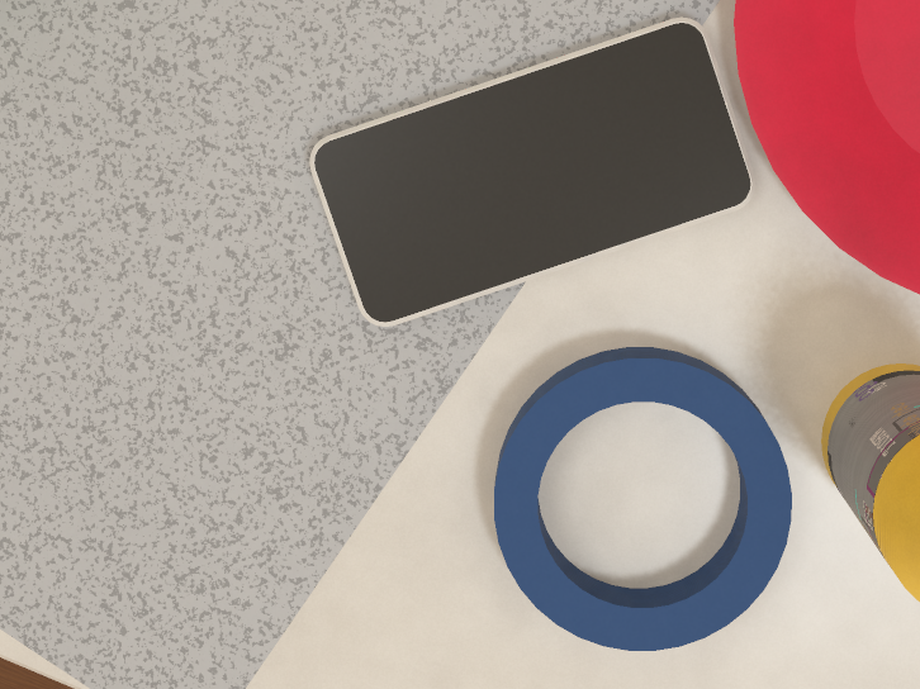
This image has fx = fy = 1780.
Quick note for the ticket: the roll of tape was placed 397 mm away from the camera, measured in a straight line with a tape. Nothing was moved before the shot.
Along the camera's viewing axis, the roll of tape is 397 mm out.
